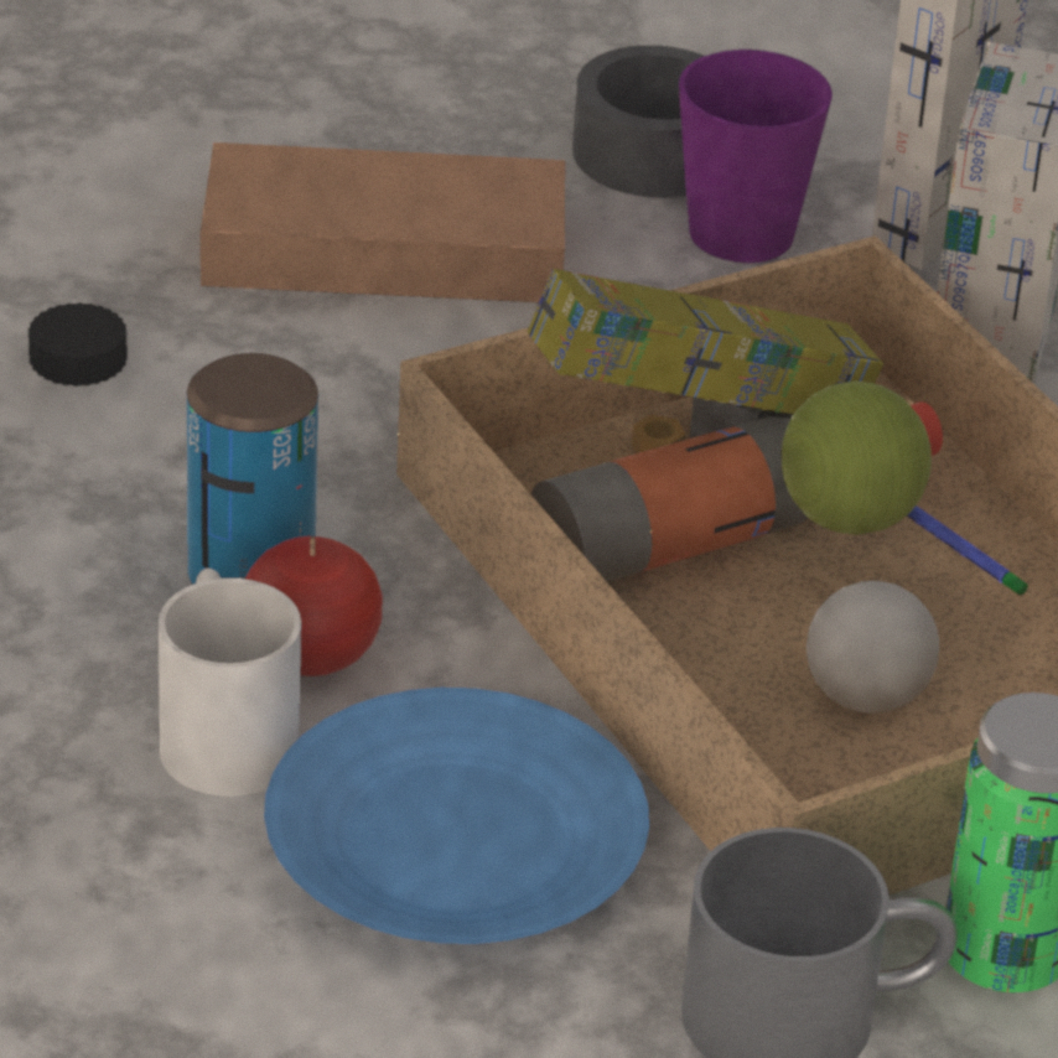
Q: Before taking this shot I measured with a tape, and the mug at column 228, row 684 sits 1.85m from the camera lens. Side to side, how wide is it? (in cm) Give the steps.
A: Depth ~ 185.0 cm (as stated)
Edge pixels: (159, 682), (299, 682)
Span in the image = 299 - 159 = 140 px
Focal length ~ 3850 px
True span = depth * span in the image / focal length = 185.0 * 140 / 3850 = 6.7 cm
